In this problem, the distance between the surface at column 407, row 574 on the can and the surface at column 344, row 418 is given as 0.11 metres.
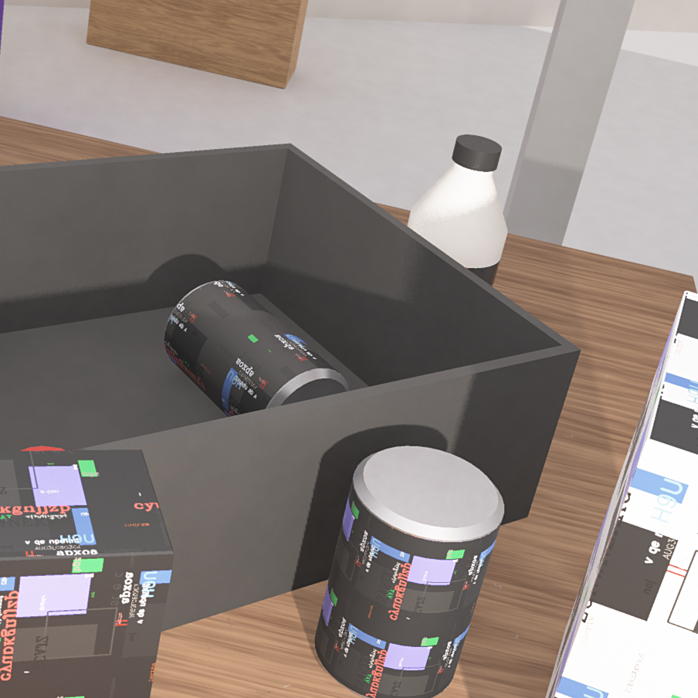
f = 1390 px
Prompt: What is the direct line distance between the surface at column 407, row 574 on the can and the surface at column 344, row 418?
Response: 0.11 metres

